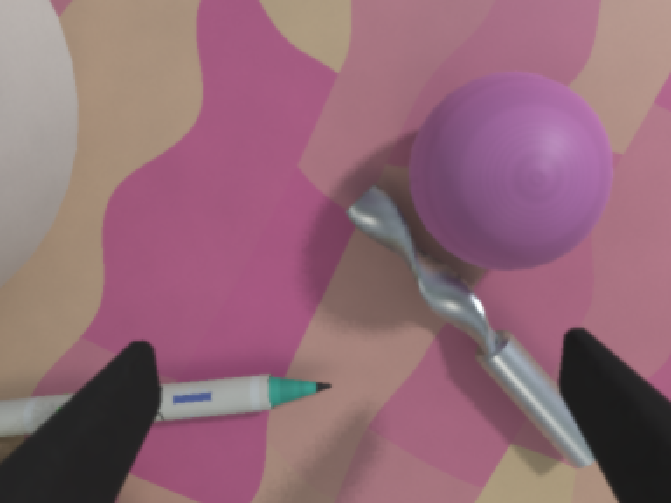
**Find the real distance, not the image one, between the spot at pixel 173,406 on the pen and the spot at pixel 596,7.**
Around 13 centimeters.

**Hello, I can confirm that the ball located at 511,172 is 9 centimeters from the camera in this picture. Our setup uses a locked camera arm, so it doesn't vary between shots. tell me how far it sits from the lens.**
9 centimeters.

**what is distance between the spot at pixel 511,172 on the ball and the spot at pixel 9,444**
Around 13 centimeters.

